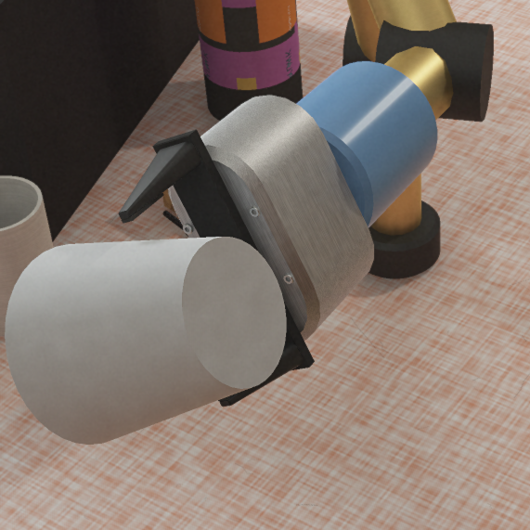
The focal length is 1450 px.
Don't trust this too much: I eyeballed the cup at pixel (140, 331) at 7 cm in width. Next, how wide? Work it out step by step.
Depth ≈ 58.6 cm
Edges: (112, 242), (177, 415)
Size in the image = √((177 − 112)² + (415 − 242)²) = 185 px
True size = depth × size in the image / focal length = 58.6 × 185 / 1450 = 7.5 cm
